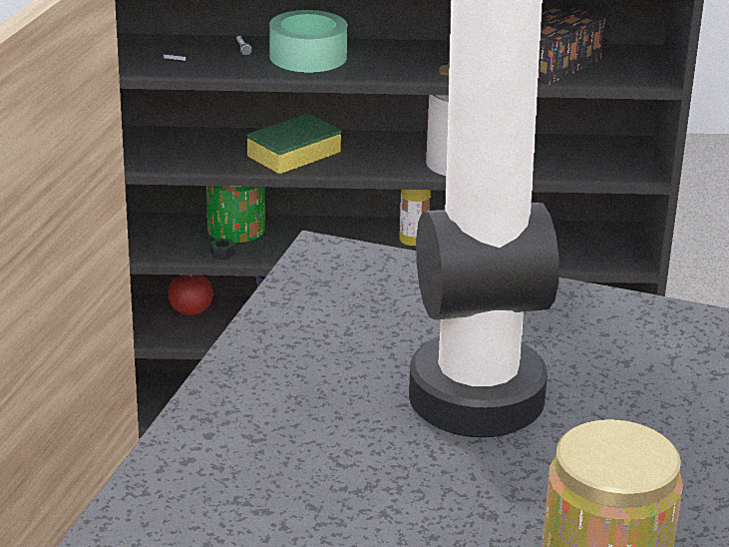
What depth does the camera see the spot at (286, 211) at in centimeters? around 260cm
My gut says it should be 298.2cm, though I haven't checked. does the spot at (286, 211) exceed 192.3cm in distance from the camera yes
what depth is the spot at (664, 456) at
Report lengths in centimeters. around 112.2cm
